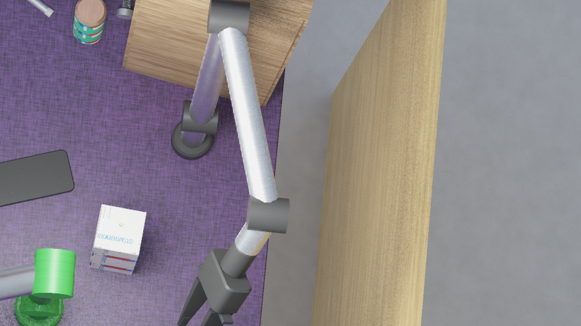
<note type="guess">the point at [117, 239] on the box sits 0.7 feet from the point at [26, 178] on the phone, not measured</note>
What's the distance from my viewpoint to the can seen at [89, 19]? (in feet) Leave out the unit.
12.5
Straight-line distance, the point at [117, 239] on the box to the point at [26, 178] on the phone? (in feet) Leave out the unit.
0.9
